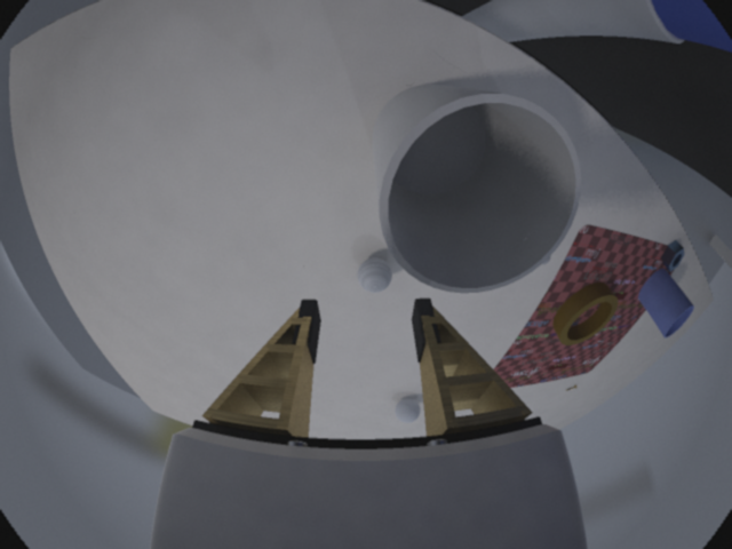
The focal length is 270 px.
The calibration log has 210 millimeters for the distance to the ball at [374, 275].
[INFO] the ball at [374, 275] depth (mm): 210
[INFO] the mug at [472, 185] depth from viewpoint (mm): 171
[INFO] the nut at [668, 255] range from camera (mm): 207
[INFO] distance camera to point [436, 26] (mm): 113
